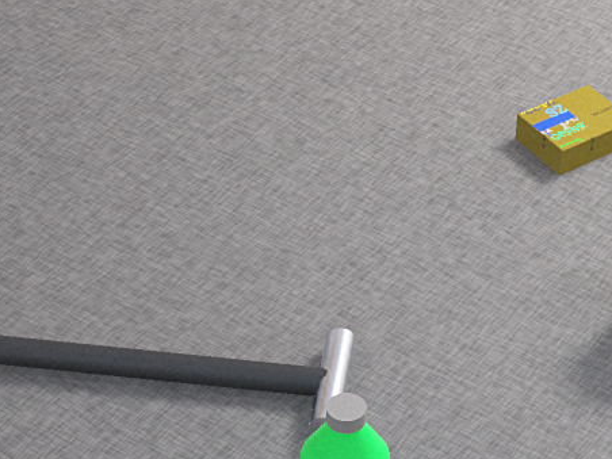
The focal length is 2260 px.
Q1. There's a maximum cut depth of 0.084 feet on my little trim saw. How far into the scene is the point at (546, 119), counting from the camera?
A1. ~7.1 feet

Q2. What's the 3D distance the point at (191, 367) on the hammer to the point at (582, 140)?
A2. ~1.6 feet

